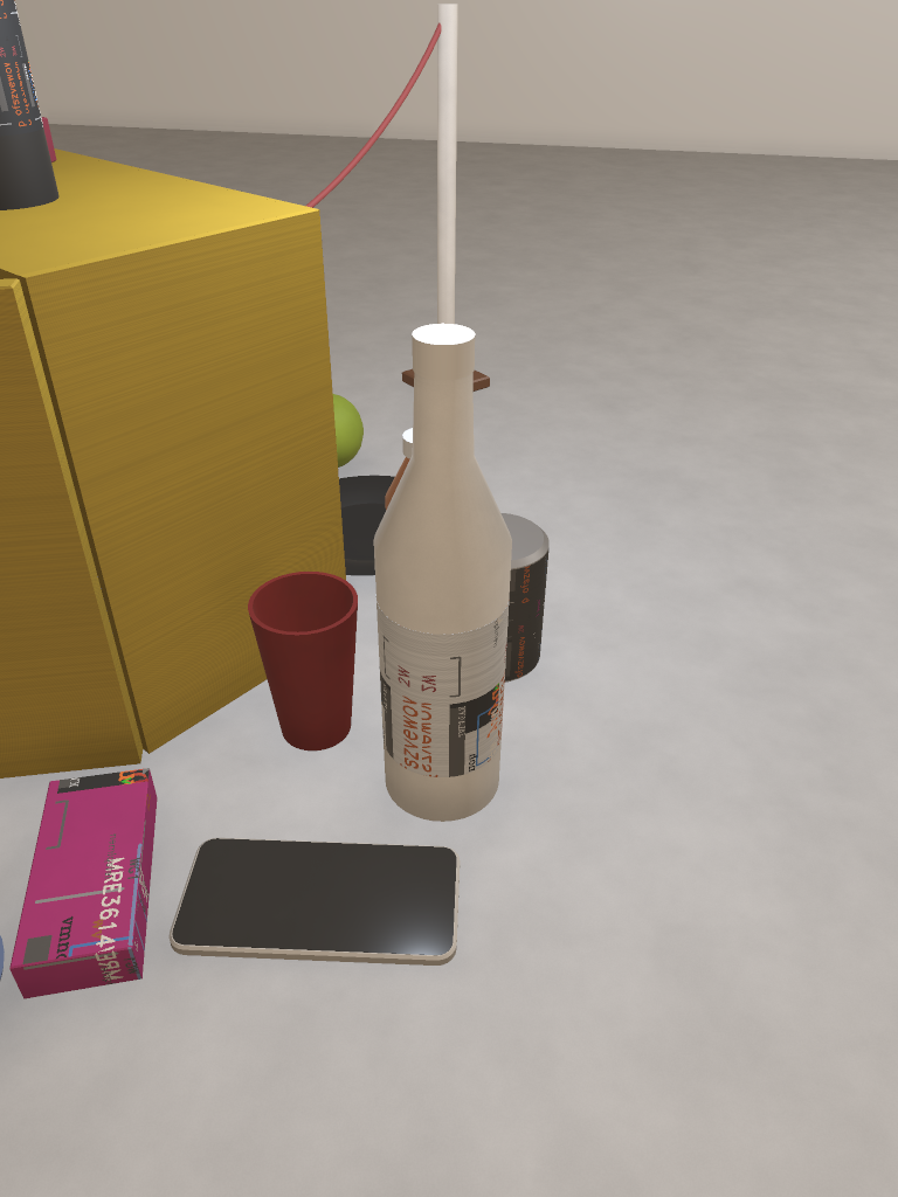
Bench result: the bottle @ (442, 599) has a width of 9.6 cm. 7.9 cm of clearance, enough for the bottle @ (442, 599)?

No

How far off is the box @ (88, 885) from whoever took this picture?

Around 65.9 cm

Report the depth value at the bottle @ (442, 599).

Around 62.6 cm

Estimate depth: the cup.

Around 74.8 cm

